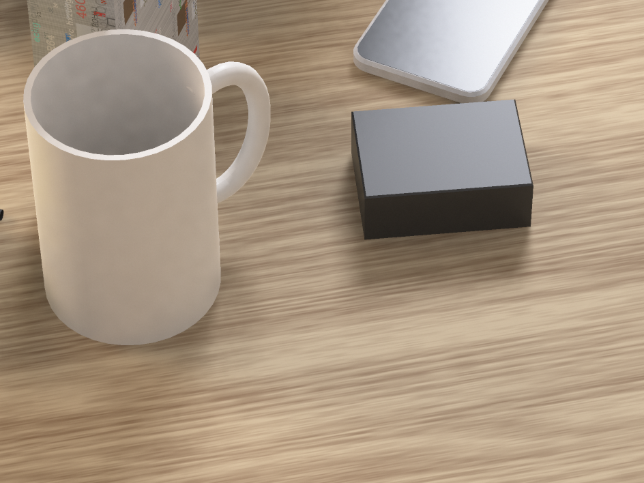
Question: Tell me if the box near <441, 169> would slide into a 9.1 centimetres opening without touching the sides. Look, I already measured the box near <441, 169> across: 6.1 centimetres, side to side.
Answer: Yes

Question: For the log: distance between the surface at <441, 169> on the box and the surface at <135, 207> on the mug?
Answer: 12.7 centimetres

